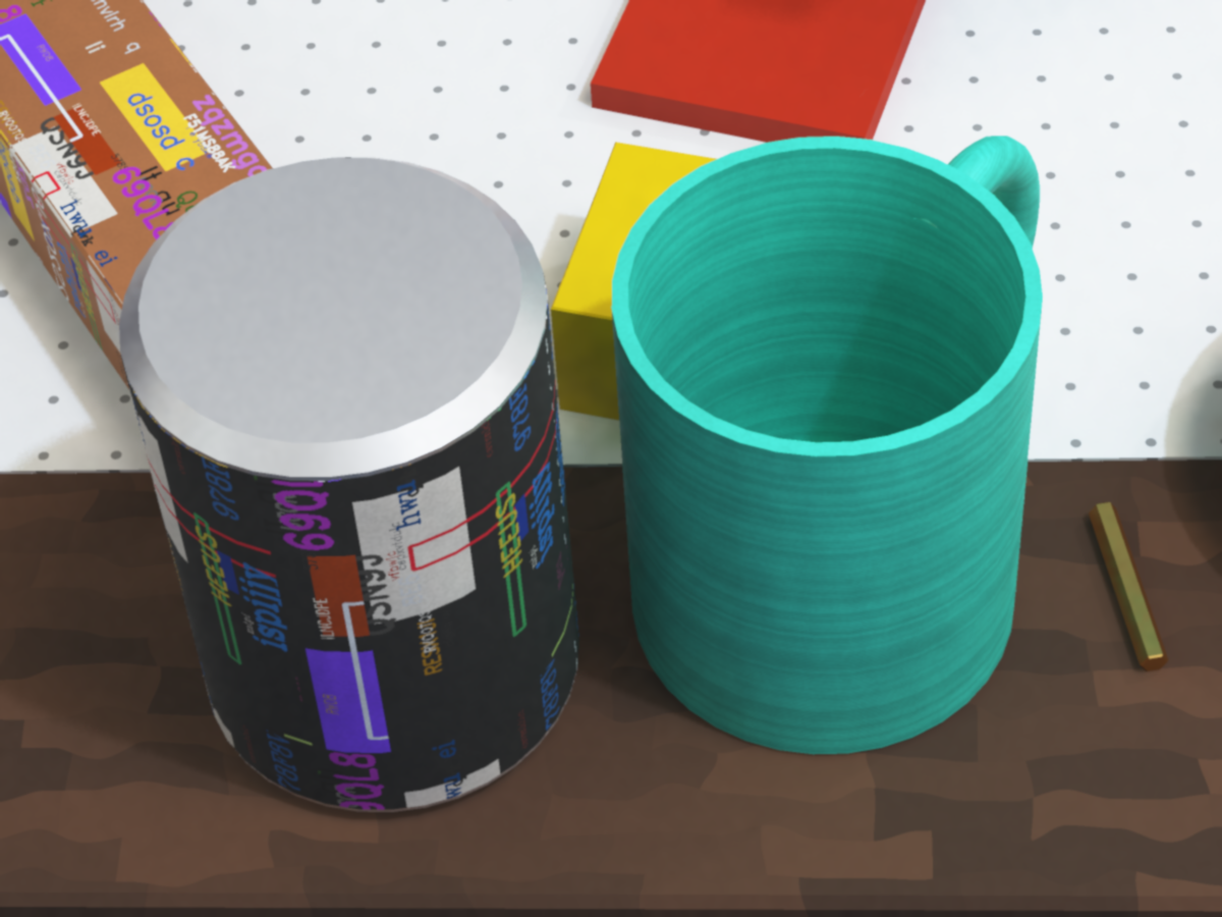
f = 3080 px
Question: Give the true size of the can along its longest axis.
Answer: 12.6 centimeters

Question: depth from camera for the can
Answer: 50.9 centimeters

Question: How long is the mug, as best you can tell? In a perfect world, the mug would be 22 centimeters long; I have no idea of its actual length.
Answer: 11.8 centimeters

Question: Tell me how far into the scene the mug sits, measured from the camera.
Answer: 61.3 centimeters

